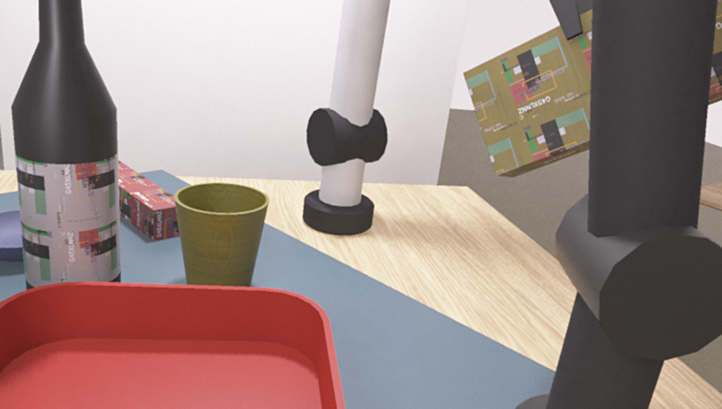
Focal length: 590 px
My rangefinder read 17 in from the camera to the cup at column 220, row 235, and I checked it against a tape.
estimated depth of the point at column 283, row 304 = 15.7 in
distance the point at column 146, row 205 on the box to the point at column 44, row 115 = 8 in
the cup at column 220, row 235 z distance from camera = 17 in
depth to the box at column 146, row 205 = 21.3 in
